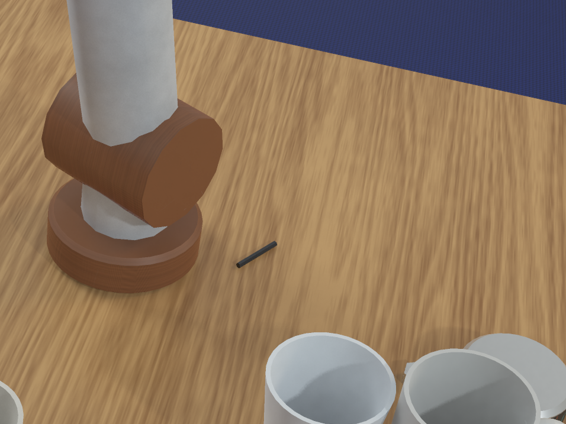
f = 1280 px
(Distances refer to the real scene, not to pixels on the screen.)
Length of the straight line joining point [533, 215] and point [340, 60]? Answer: 27.2 cm.
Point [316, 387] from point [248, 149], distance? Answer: 34.6 cm.
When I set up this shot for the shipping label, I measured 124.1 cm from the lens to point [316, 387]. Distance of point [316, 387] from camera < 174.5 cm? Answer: Yes.
